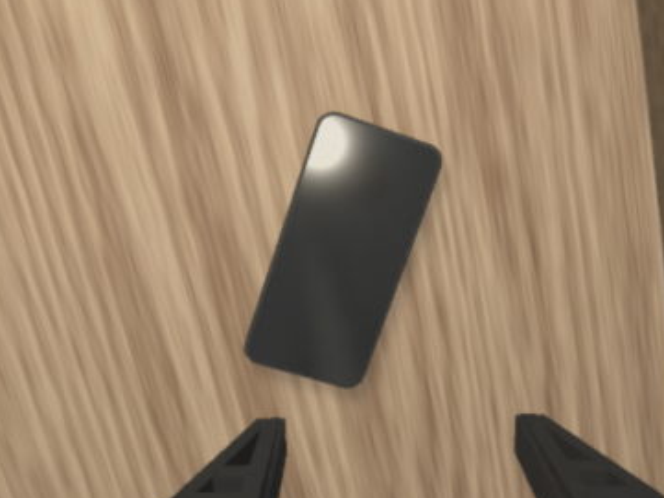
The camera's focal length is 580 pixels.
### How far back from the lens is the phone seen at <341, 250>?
30.2 centimeters.

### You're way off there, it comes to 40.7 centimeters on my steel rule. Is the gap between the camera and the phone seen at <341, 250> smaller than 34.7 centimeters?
No.

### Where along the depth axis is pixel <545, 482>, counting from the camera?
14.7 centimeters.

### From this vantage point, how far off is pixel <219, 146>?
39.7 centimeters.

